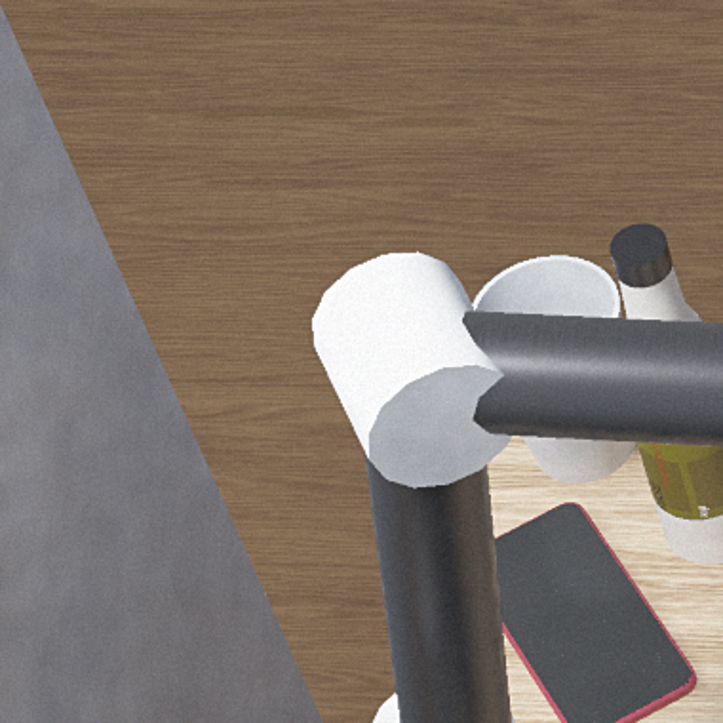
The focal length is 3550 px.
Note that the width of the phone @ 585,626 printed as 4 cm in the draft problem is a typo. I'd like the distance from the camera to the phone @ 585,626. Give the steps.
Real size ≈ 7.7 cm
Opposite edges: (521, 661), (636, 587)
Size in the image = √((636 - 521)² + (661 - 587)²) = 137 px
Depth = focal length · real size / size in the image = 3550 · 7.7 / 137 = 199.5 cm
